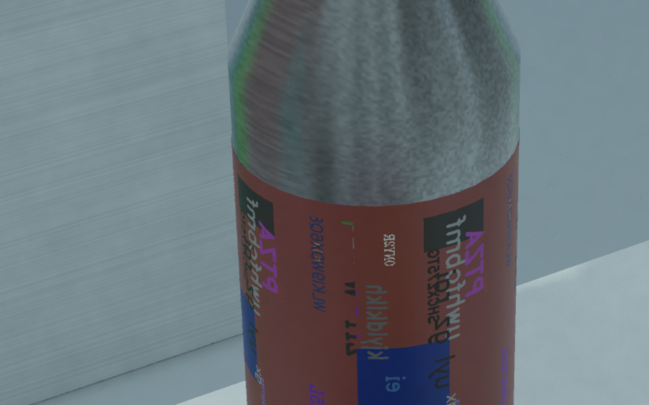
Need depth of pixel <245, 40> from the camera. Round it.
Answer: Roughly 16 in
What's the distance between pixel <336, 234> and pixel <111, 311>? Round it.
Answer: Roughly 53 in
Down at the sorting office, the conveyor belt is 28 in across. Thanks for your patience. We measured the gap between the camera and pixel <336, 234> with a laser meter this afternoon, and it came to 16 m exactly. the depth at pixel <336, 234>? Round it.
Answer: 16 m can't be right. It looks like about 16 in.
